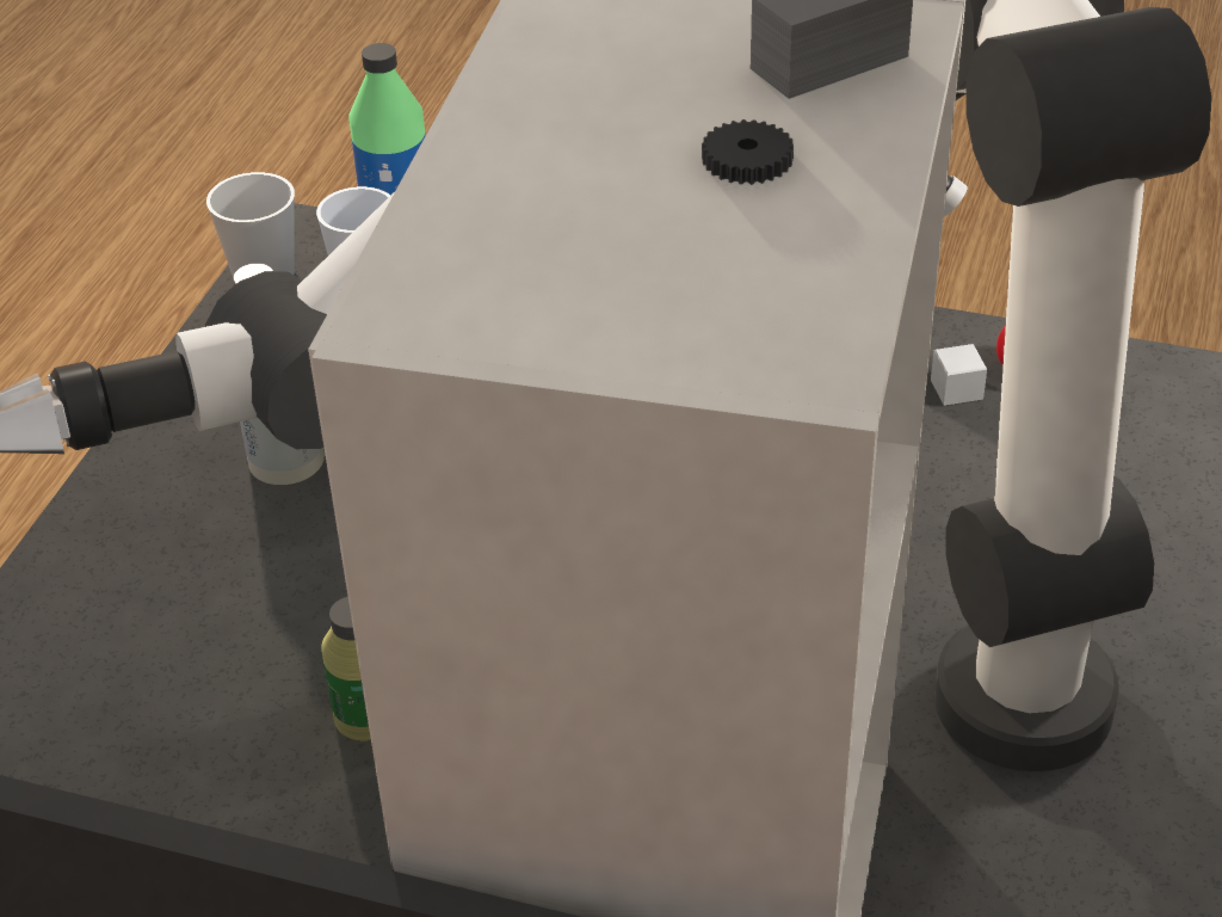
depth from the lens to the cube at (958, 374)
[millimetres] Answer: Around 1679 mm.
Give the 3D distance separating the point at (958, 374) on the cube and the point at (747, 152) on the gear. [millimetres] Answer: Around 822 mm.
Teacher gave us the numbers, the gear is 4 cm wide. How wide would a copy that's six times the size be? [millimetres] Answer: 240 mm.
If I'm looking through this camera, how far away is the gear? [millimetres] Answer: Around 886 mm.
